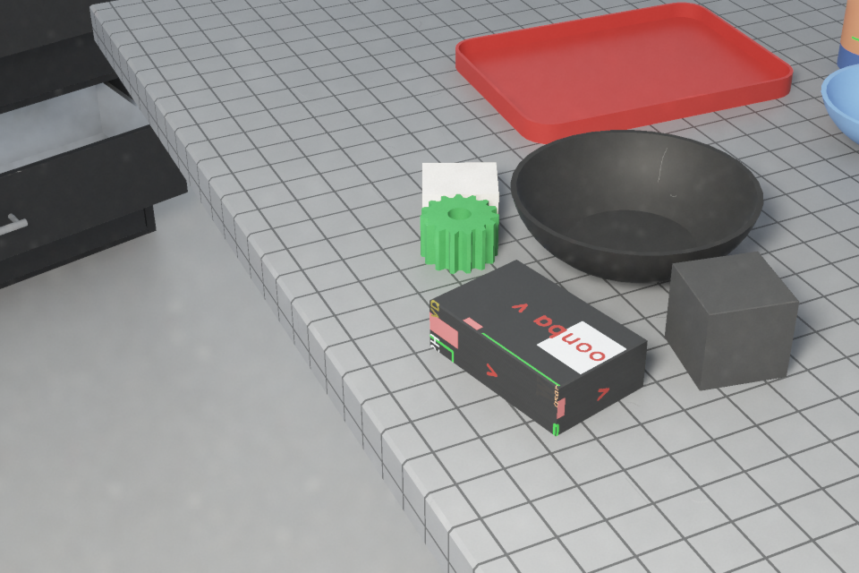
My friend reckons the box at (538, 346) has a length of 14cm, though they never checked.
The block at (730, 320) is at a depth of 60.6cm.
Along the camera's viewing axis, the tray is 89.7cm out.
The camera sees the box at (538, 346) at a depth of 60.8cm.
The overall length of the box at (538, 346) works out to 9.1cm.
